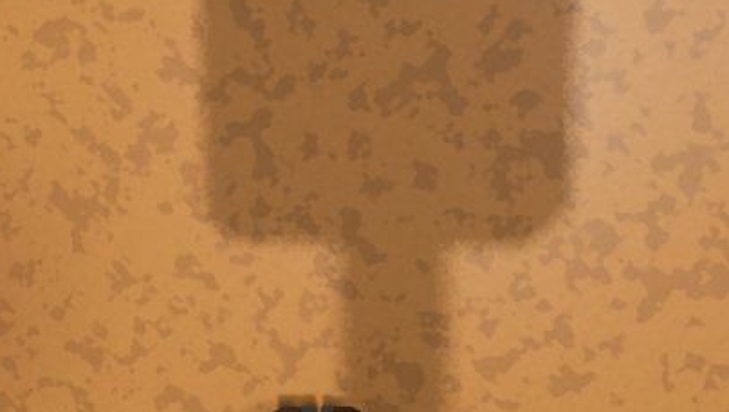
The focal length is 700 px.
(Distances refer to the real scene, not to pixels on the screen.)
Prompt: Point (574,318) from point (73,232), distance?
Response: around 7.5 cm

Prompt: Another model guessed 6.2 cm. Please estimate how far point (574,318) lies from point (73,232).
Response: around 7.5 cm

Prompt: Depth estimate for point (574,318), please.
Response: around 10.1 cm

